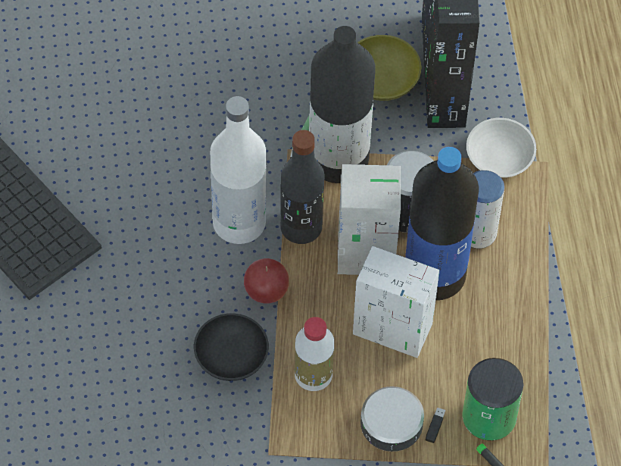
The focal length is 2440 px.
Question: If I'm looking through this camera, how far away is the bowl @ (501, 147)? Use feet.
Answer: 11.7 feet.

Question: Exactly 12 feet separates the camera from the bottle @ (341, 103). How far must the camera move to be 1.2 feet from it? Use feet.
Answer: 10.8 feet.

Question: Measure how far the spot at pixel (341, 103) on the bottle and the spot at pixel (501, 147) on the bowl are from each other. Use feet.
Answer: 1.2 feet.

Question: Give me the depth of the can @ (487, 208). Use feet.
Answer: 12.1 feet.

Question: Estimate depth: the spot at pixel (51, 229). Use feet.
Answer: 12.4 feet.

